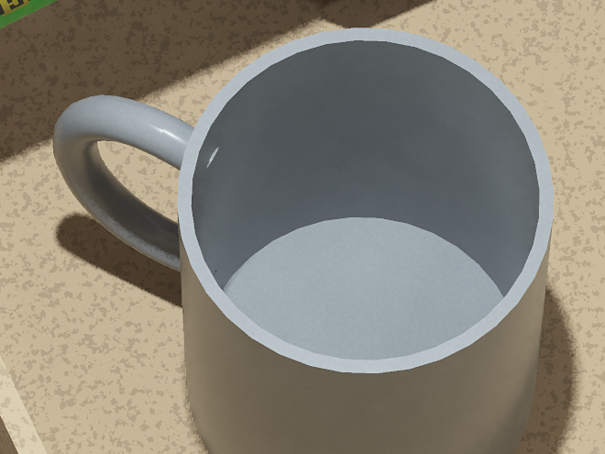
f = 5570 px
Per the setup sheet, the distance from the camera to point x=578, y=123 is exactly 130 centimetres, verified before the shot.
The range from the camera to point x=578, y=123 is 130 centimetres.
